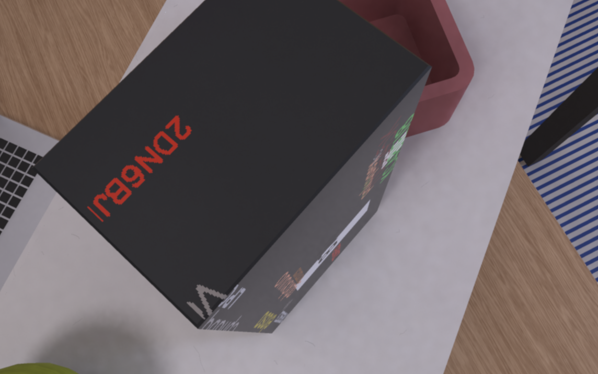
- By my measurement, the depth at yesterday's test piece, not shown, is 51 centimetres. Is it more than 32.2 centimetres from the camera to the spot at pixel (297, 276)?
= No
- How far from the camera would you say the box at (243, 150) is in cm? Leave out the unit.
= 13.9
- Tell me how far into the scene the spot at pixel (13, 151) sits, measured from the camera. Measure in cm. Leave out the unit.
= 85.2
